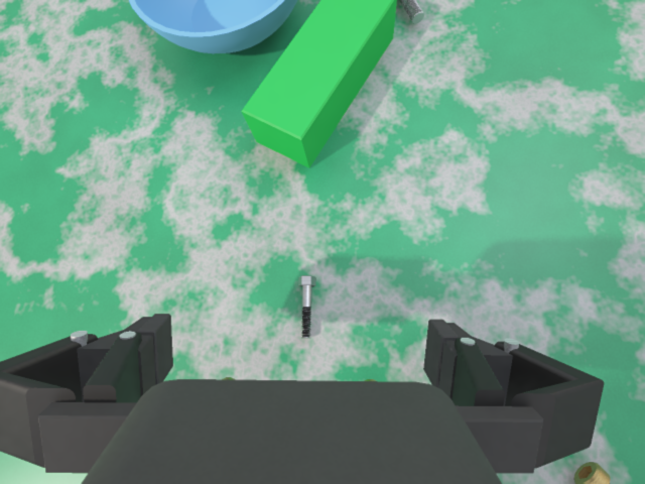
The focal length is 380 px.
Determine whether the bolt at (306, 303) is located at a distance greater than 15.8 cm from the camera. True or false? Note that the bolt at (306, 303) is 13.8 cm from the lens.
false
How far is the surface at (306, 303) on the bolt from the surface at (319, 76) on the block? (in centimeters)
8.5 cm
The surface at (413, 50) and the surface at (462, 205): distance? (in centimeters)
7.6 cm
